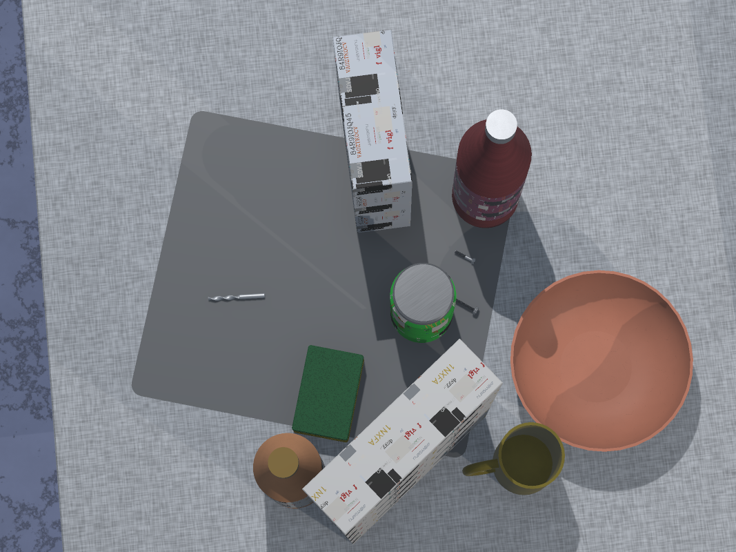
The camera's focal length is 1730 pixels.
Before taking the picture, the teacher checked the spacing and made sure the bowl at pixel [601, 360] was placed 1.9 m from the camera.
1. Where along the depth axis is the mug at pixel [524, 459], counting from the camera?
1.88 m
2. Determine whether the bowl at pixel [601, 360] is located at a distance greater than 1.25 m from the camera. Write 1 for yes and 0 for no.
1
